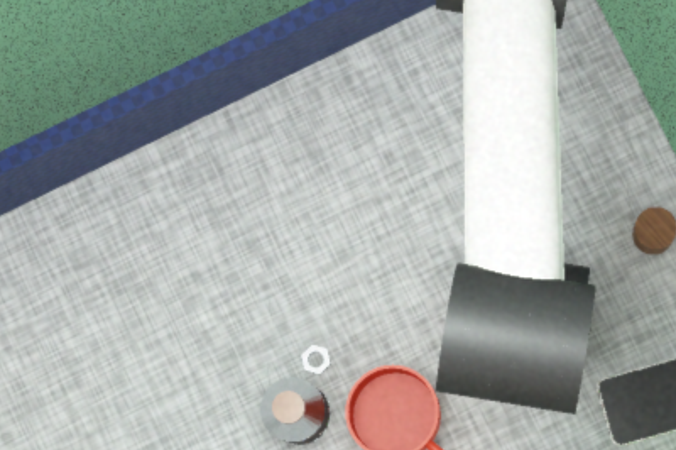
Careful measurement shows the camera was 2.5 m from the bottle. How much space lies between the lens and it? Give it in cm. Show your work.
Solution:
Distance from the camera ≈ 250.0 cm (given)
Answer: 250.0 cm
